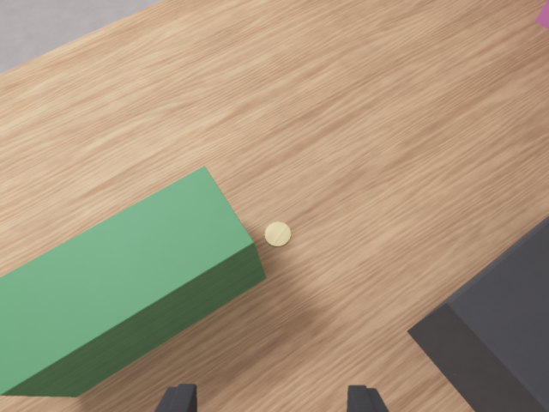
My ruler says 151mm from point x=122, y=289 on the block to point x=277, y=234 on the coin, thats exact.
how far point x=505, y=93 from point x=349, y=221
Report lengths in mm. I get 236mm.
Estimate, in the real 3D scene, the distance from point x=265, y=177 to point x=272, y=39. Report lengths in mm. It comes to 207mm.
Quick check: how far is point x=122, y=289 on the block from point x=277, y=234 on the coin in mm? It's 151mm, as stated.
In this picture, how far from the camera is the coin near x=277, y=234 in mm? That's 364mm.
